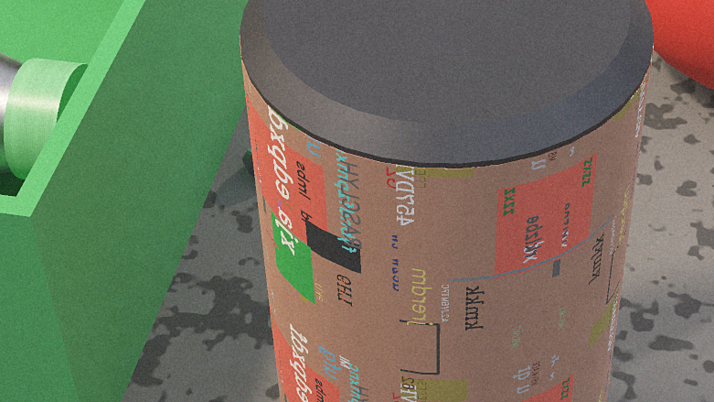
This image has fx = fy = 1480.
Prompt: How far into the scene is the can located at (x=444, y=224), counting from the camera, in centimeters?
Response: 22.2 cm

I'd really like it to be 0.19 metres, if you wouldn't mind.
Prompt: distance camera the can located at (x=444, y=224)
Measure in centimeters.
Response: 22.2 cm

